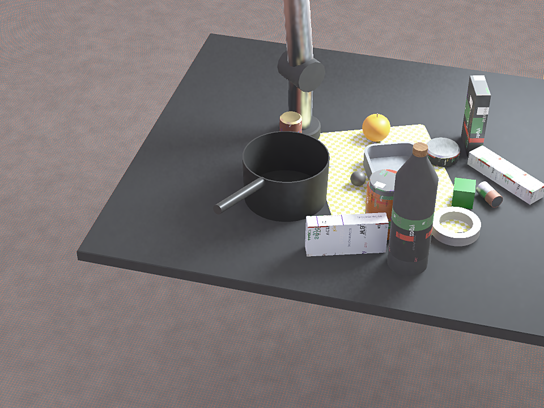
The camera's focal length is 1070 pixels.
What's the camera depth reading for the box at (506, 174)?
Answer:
253 centimeters
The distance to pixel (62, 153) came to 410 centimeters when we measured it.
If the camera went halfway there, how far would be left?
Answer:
205 centimeters
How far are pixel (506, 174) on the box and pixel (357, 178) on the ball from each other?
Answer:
35 centimeters
